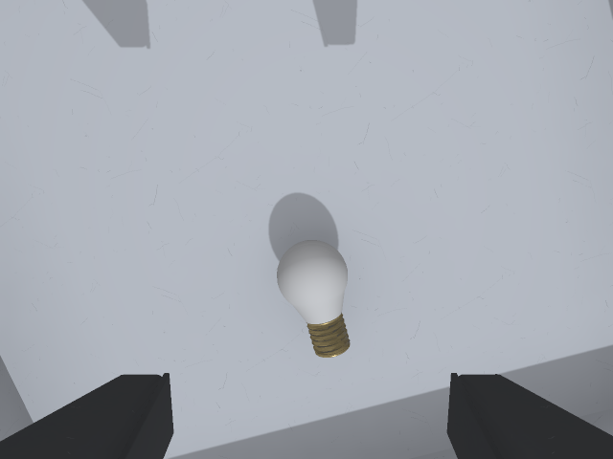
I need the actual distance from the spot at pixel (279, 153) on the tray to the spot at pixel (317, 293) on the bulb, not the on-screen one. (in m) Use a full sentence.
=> The 3D distance between the spot at pixel (279, 153) on the tray and the spot at pixel (317, 293) on the bulb comes to 0.045 metres.
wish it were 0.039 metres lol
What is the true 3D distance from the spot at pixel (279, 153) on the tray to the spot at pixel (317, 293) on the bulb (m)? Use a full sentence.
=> In the real scene, the spot at pixel (279, 153) on the tray and the spot at pixel (317, 293) on the bulb are separated by 0.045 metres, point to point.
